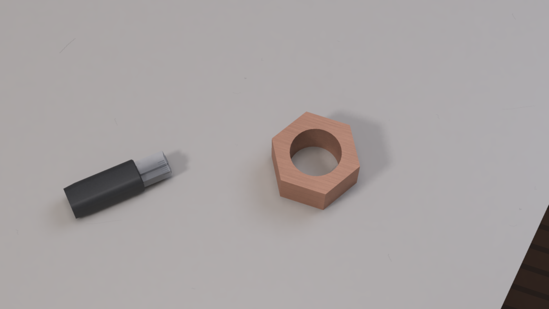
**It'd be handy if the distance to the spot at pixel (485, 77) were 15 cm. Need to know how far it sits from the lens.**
Depth: 57.3 cm.

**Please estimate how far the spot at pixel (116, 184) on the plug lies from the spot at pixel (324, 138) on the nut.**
10.3 cm or so.

